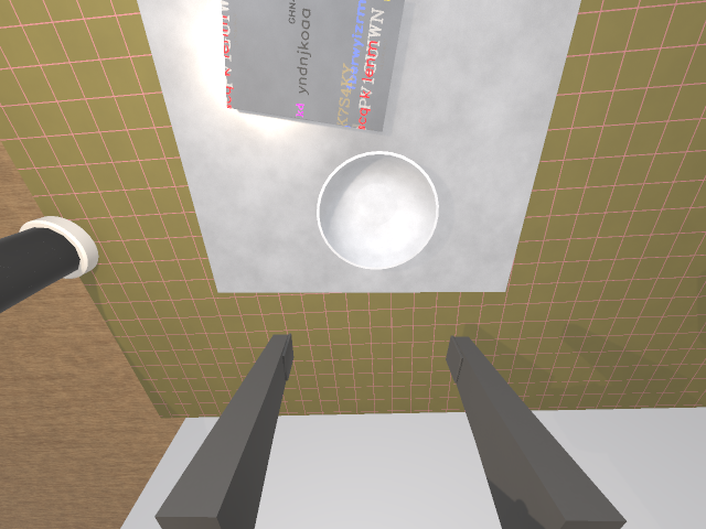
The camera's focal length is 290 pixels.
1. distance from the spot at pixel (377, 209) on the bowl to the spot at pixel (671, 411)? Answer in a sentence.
The distance is about 80.2 cm.
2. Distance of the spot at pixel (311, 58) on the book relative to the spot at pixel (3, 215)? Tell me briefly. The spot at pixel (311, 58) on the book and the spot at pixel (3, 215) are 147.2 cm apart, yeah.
According to the information above, 147.2 cm.
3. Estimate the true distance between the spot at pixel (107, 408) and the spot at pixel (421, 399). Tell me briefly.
185.2 cm
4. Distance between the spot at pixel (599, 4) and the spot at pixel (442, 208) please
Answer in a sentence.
I get 23.9 cm.
